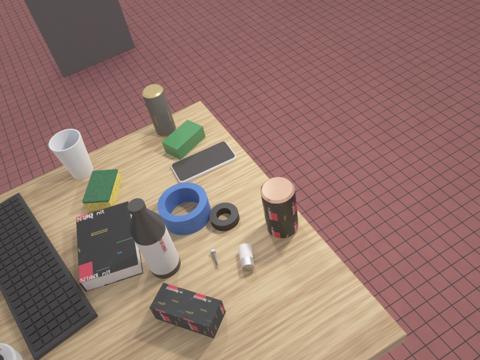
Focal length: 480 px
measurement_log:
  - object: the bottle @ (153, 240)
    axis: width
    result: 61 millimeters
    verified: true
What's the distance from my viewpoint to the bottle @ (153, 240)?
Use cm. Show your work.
Physical span ~ 6.1 cm (as stated)
Opposite edges: (136, 245), (167, 230)
Span in the image = sqrt((167 - 136)**2 + (245 - 230)**2) = 34 px
Distance from the camera = focal length * physical span / span in the image = 480 * 6.1 / 34 = 86.1 cm
